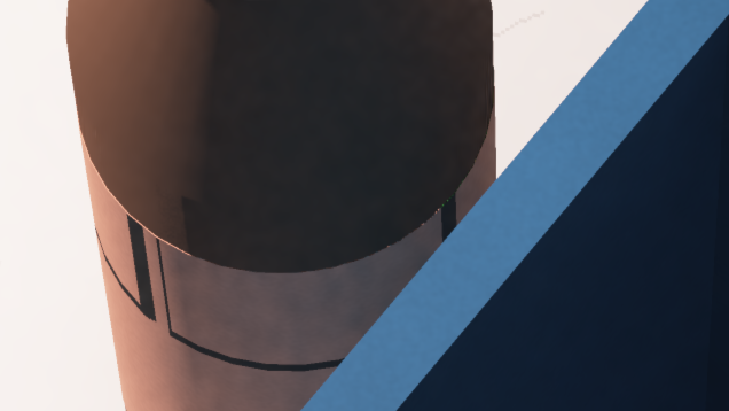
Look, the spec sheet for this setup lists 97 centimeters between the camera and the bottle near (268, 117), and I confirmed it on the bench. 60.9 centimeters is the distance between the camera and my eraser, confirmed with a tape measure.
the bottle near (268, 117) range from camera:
97 centimeters
